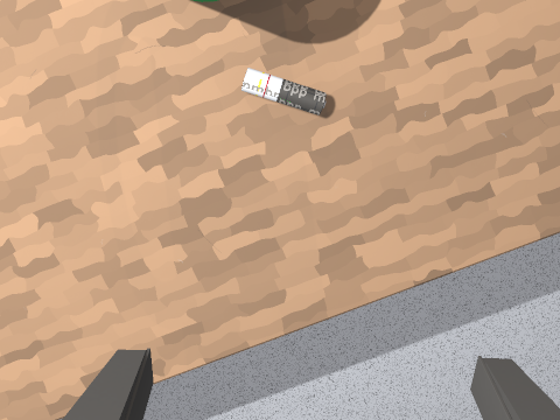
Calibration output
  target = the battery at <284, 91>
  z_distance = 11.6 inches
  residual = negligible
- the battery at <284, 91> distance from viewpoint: 11.6 inches
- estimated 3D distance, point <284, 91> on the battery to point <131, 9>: 3.7 inches
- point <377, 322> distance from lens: 38.4 inches
